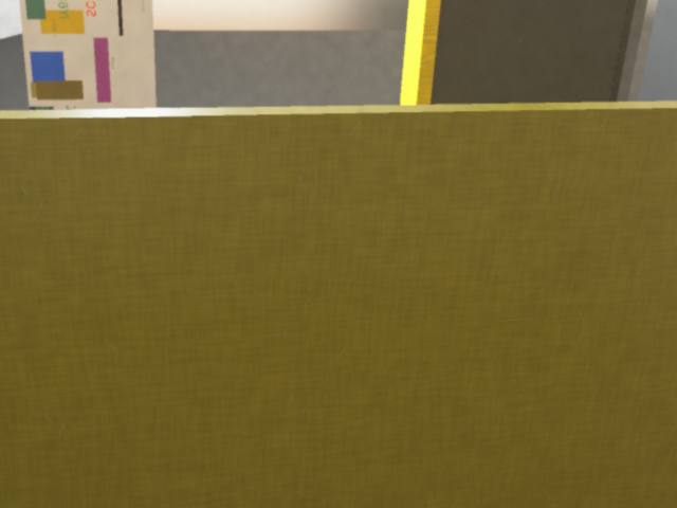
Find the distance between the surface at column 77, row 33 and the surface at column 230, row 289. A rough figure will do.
around 195 centimetres
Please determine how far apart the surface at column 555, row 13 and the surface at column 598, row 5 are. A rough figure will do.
around 5 centimetres
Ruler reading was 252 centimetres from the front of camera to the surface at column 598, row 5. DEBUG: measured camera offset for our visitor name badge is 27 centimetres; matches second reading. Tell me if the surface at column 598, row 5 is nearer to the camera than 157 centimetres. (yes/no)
no
